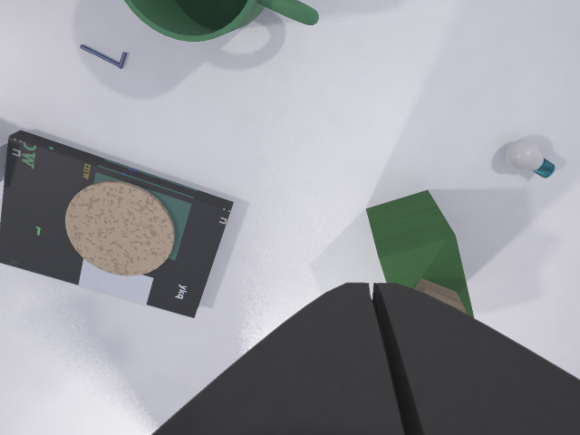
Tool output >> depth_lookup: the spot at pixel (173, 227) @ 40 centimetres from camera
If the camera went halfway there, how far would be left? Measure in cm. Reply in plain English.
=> It works out to 20 centimetres.
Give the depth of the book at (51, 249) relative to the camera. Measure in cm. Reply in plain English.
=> The book at (51, 249) has a depth from the camera of 41.7 centimetres.
